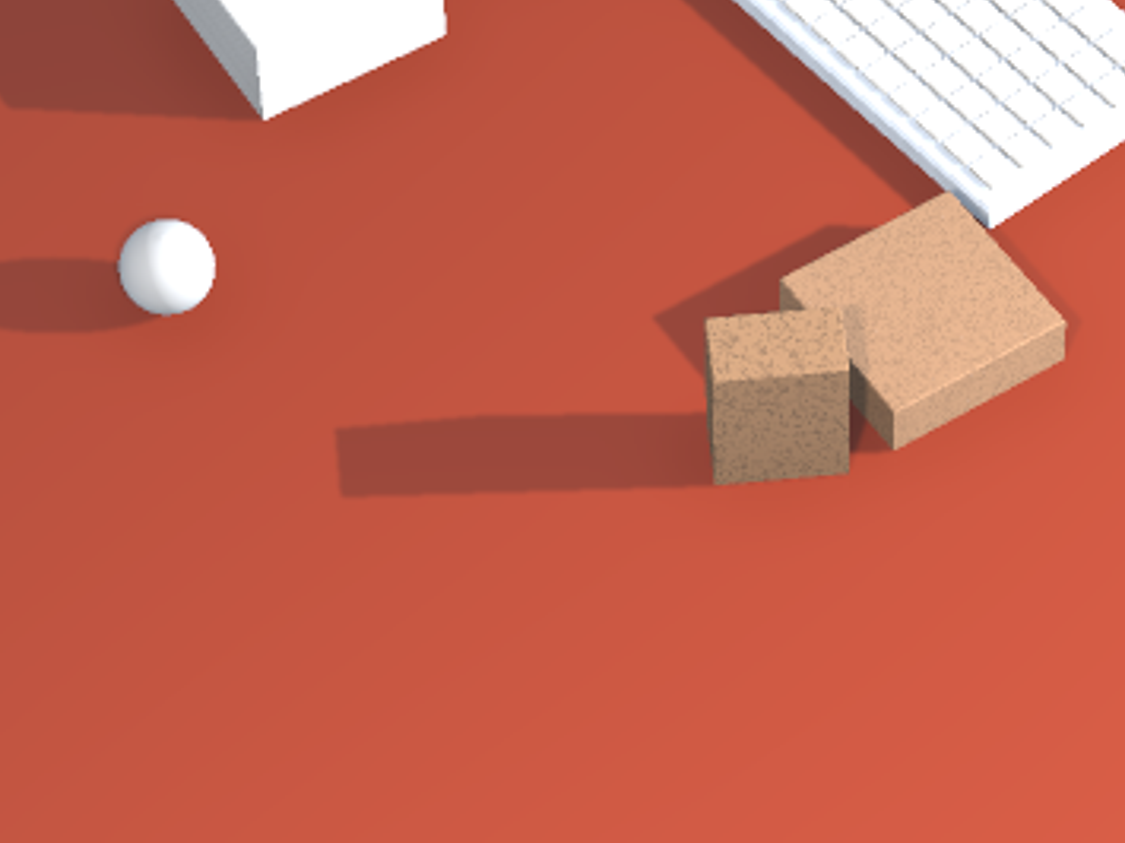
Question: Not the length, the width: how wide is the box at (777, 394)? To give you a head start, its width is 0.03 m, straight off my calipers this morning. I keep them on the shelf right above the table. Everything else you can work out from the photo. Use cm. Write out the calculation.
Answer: True size: about 3.0 cm (as stated)
No estimate is needed, so the answer is 3.0 cm.
